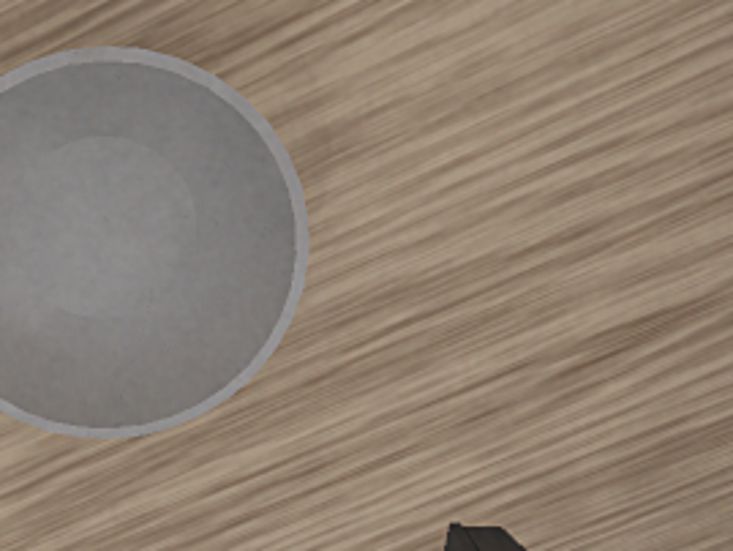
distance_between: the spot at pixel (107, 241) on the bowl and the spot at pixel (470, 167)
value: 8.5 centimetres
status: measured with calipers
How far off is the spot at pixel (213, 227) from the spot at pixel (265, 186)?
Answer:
2 centimetres.
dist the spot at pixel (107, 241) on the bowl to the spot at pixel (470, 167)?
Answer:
8.5 centimetres.
